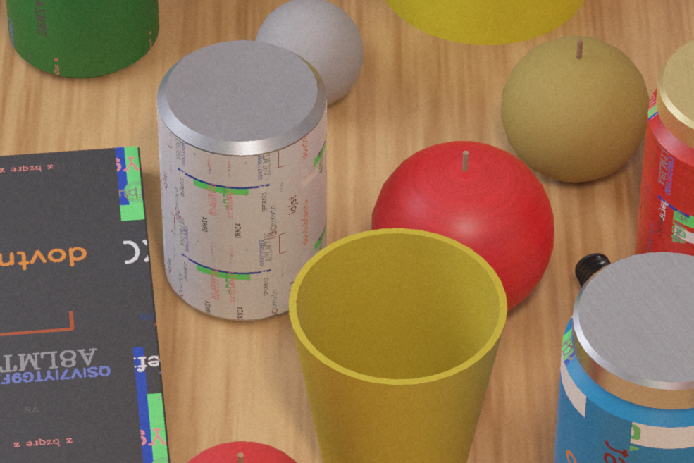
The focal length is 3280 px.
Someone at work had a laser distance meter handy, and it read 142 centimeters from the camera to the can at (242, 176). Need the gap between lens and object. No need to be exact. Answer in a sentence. The camera is 142 centimeters from the can at (242, 176).
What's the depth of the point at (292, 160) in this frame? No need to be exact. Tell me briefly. Depth: 142 centimeters.
